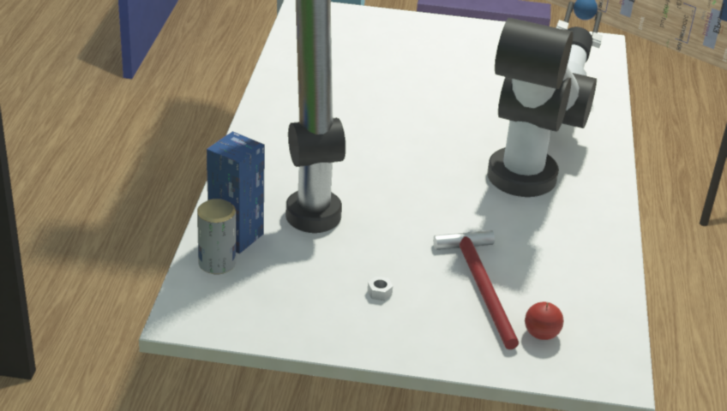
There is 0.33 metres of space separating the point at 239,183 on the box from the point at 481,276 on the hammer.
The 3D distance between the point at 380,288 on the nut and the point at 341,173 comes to 0.28 metres.
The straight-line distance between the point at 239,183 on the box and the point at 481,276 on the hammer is 0.33 metres.
